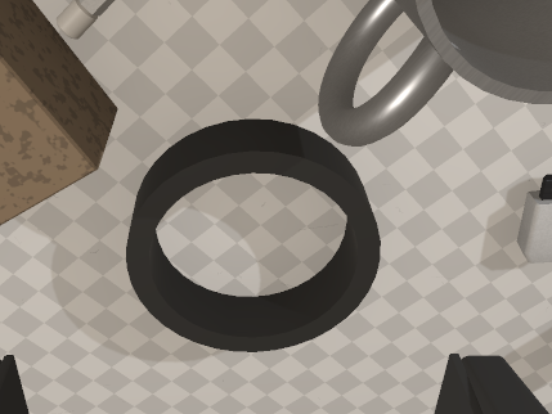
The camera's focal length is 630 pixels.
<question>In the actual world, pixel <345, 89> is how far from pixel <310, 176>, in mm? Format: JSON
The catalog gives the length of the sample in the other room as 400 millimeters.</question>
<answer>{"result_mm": 41}</answer>
